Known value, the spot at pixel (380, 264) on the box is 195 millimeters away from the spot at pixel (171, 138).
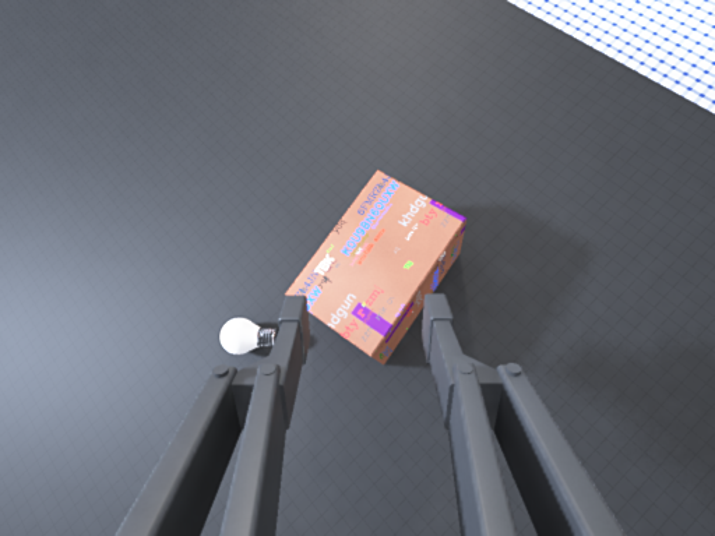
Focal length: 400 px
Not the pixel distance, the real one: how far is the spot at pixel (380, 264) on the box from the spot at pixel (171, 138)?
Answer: I get 195 millimeters.
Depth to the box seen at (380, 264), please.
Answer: Depth: 176 millimeters.
